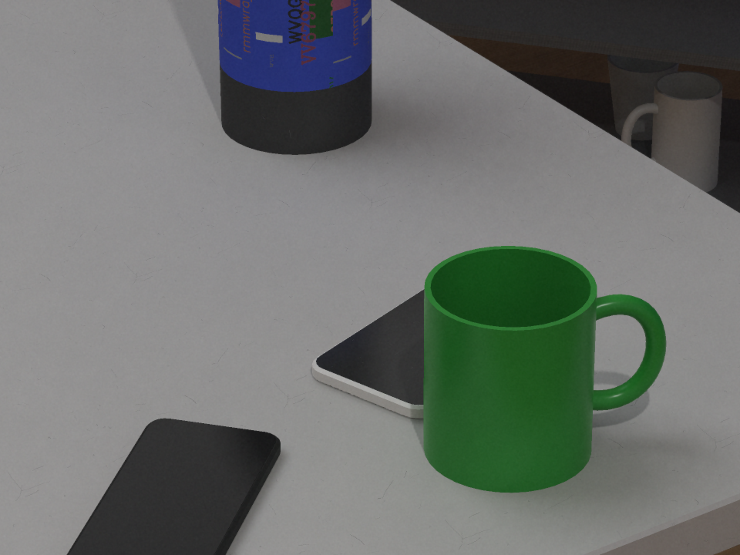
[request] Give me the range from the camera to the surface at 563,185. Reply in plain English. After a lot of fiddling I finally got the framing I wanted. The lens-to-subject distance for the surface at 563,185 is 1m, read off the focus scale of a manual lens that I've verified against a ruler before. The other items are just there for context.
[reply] That's 1m.
